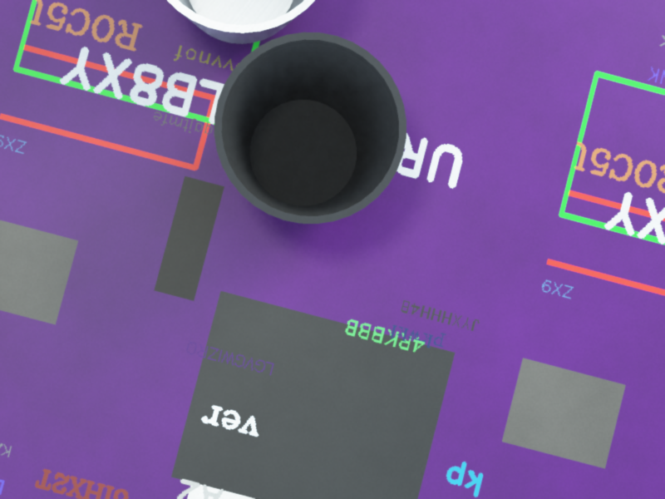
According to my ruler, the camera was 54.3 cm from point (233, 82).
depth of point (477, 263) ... 61.3 cm.
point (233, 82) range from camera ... 54.3 cm.
